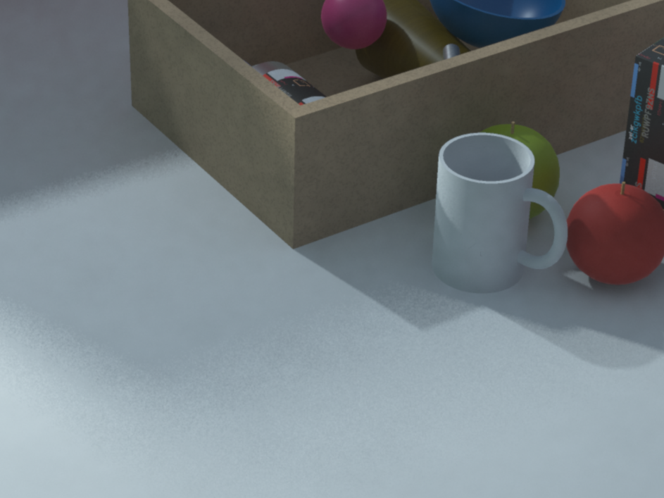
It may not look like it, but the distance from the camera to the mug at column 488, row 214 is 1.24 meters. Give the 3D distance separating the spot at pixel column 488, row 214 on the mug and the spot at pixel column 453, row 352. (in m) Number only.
0.09
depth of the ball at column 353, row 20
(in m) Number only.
1.41
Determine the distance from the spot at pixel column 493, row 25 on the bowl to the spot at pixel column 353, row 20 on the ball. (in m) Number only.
0.1
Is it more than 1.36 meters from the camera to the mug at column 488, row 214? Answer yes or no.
No
